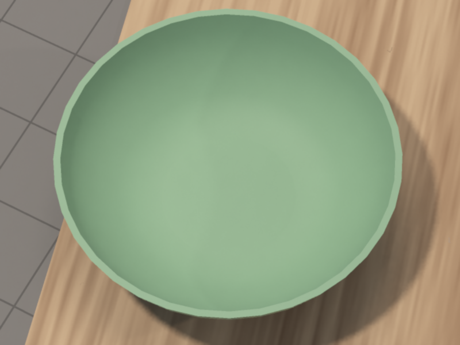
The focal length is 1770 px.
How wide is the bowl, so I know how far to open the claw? 5.9 inches
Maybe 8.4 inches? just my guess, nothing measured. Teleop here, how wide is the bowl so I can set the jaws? 5.9 inches
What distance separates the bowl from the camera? 31.5 inches
